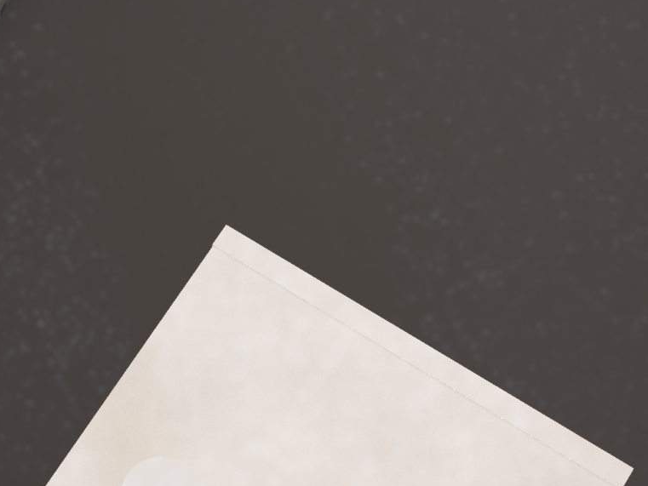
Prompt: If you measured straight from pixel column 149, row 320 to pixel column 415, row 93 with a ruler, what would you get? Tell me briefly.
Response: Measured in 3D, the distance from pixel column 149, row 320 to pixel column 415, row 93 is 21.8 cm.

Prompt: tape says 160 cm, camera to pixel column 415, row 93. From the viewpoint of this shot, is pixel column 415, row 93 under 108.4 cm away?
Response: Nope.

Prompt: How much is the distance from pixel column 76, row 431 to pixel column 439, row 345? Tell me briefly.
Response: Measured in 3D, the distance from pixel column 76, row 431 to pixel column 439, row 345 is 21.7 cm.

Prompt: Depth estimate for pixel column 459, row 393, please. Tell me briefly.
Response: The camera sees pixel column 459, row 393 at a depth of 122.1 cm.

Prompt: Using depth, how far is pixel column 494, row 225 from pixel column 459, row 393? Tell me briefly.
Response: Between pixel column 494, row 225 and pixel column 459, row 393, the distance is 35.9 cm.

